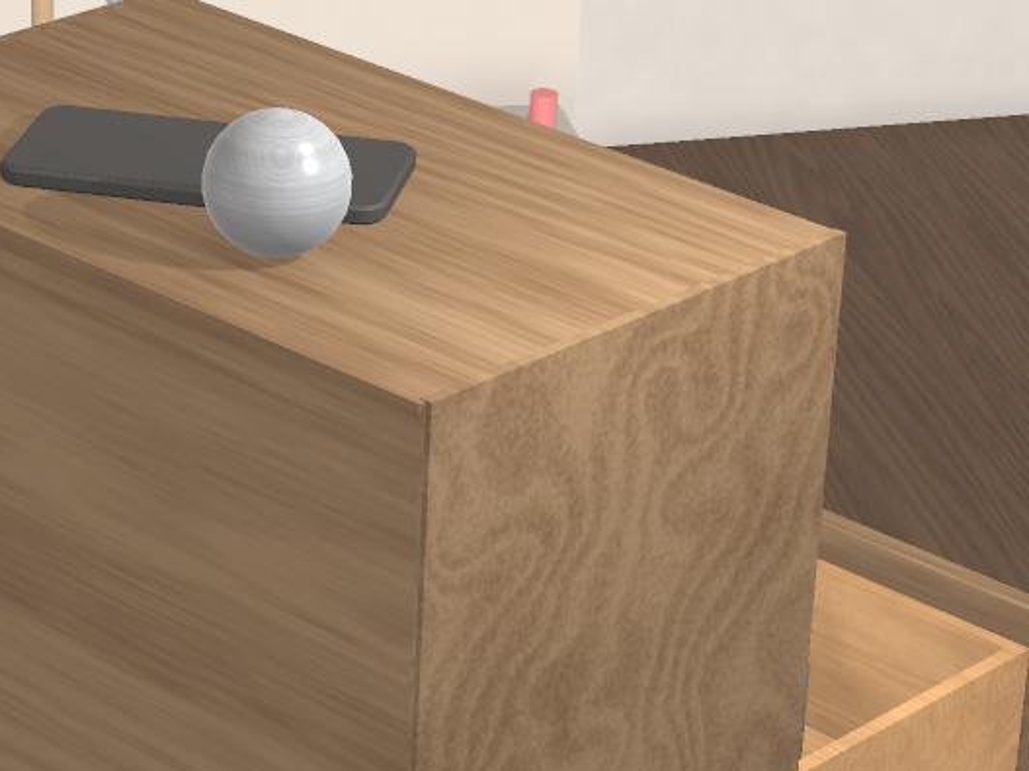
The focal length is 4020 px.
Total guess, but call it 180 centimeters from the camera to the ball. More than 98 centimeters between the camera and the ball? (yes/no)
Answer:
yes
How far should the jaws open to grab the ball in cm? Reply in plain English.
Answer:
About 6 centimeters across.
